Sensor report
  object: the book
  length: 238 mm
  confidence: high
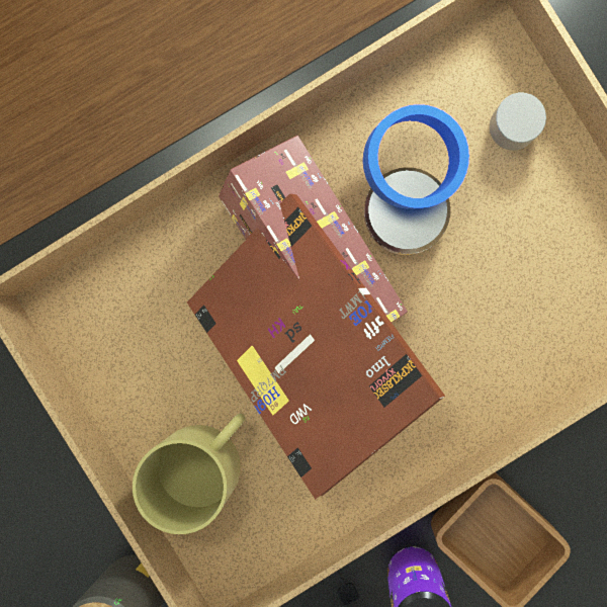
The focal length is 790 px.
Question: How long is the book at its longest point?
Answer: 238 mm

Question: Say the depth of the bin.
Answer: about 846 mm

